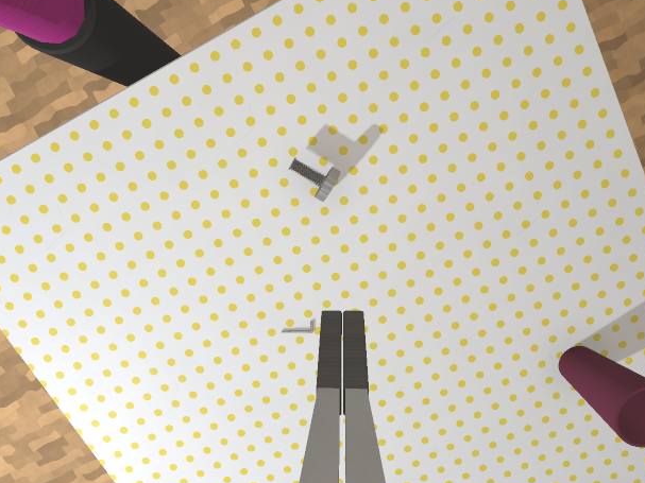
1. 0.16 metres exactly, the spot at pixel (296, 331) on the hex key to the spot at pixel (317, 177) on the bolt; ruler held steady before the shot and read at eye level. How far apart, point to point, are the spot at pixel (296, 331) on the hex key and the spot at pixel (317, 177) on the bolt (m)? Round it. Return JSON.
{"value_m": 0.16}
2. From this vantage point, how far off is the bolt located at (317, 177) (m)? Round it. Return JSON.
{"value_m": 0.37}
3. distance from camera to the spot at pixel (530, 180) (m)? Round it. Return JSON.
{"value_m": 0.4}
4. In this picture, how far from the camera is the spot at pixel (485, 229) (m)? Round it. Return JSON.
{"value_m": 0.41}
